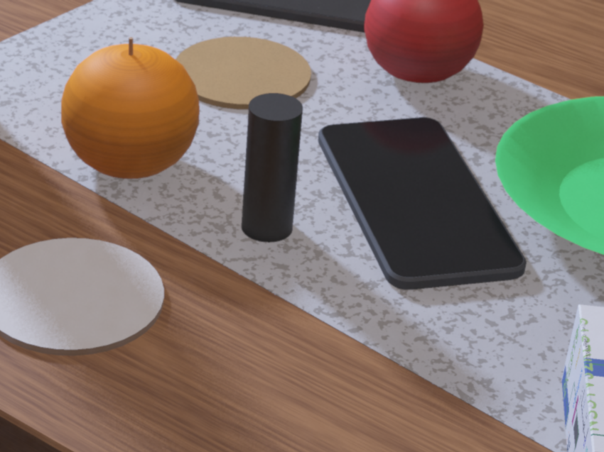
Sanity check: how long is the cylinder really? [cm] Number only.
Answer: 8.2
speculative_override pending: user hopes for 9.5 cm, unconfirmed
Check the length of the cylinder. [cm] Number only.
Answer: 8.2
